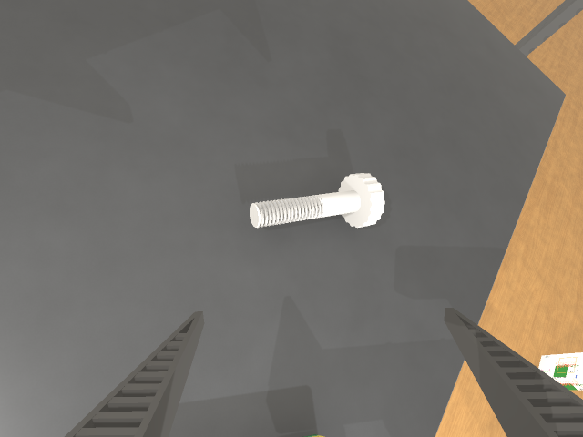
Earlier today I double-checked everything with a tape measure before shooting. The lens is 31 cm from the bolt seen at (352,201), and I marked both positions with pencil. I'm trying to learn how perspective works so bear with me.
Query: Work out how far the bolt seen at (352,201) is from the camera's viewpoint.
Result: No need to estimate: it's 31 cm.
